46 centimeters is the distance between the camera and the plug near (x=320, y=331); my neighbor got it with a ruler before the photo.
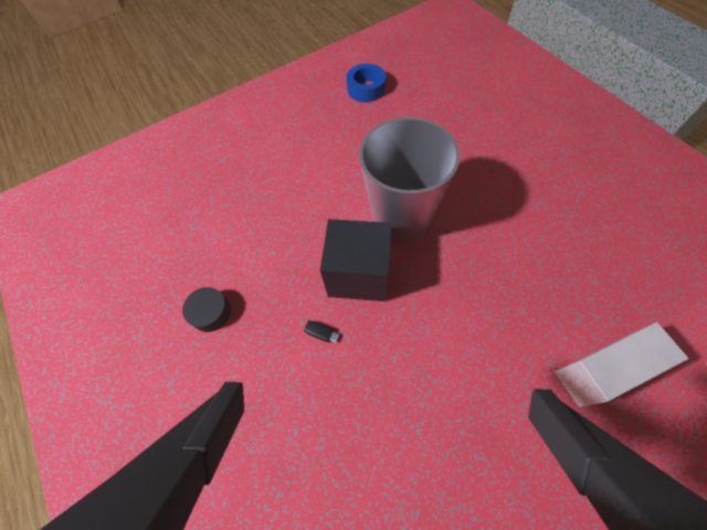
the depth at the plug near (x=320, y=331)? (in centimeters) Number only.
46
